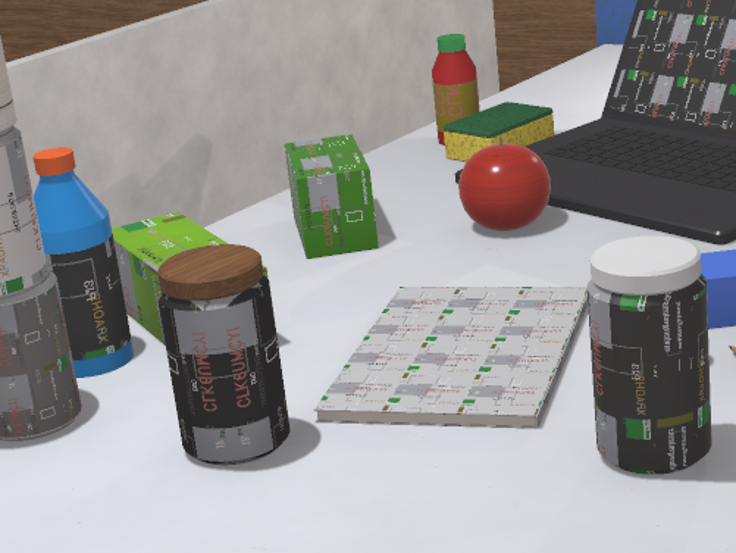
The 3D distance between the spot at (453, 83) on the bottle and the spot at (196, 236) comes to 483 millimeters.
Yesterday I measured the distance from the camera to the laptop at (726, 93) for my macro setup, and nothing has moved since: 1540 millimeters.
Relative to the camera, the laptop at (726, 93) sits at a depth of 1540 millimeters.
